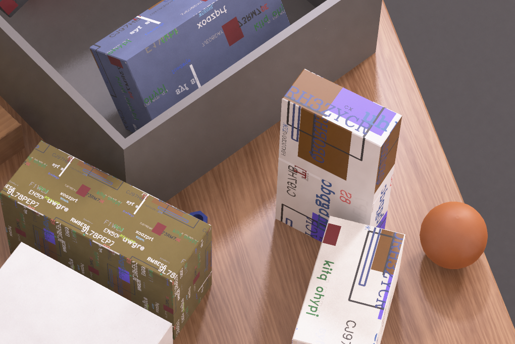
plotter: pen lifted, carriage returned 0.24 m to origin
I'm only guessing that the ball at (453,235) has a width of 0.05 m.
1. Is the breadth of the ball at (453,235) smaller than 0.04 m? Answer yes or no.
No.
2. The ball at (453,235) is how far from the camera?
~1.41 m.
